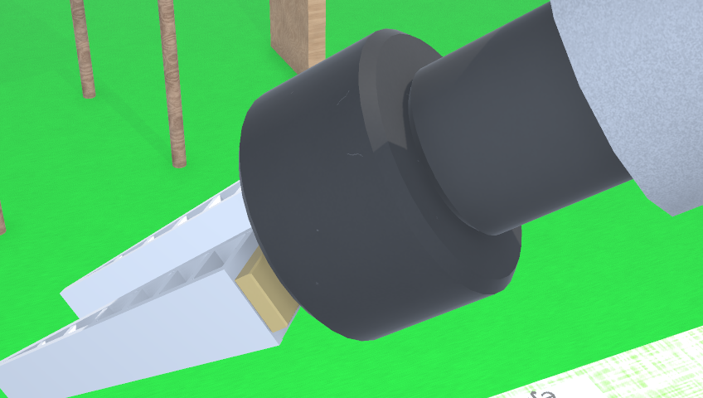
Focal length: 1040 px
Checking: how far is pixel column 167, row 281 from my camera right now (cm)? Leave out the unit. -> 30.7
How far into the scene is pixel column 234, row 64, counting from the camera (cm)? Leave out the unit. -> 246.8
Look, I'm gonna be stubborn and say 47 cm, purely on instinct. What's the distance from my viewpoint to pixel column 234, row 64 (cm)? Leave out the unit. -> 246.8
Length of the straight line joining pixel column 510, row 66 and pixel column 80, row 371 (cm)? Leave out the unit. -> 17.1
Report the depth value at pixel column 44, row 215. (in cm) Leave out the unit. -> 191.3
